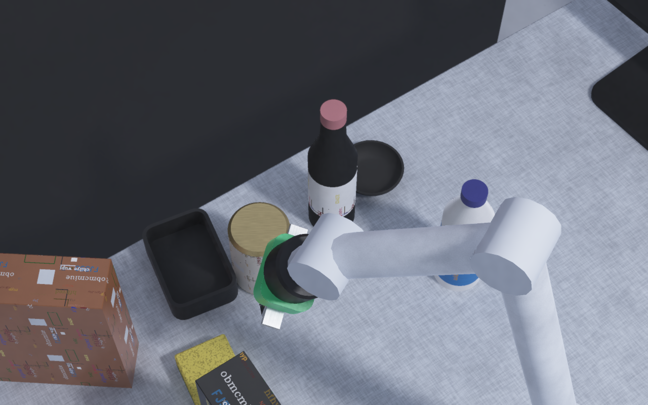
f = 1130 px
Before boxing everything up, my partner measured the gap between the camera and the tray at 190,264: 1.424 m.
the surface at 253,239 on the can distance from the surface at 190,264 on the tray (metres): 0.139
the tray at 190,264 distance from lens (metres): 1.424
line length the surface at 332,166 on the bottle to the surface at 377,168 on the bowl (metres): 0.187
